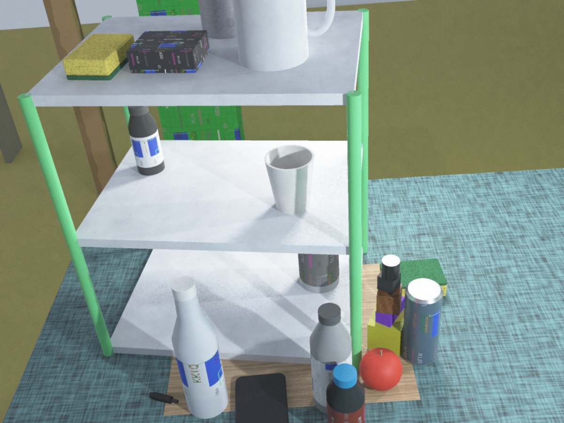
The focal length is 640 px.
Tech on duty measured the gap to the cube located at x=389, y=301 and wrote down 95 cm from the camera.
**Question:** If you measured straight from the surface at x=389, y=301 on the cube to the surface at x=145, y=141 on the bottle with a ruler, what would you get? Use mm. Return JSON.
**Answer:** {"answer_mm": 444}

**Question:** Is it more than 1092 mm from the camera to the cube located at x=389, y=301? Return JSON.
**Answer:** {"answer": false}

